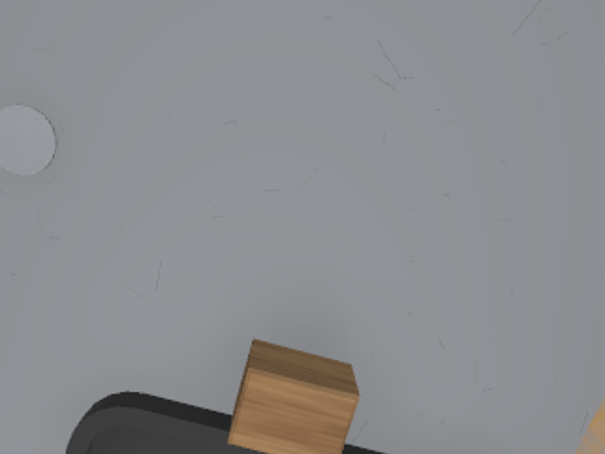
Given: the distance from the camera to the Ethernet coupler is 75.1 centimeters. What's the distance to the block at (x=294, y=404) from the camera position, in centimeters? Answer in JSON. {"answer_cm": 21.4}
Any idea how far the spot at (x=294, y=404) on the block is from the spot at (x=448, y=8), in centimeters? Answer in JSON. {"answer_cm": 14.2}
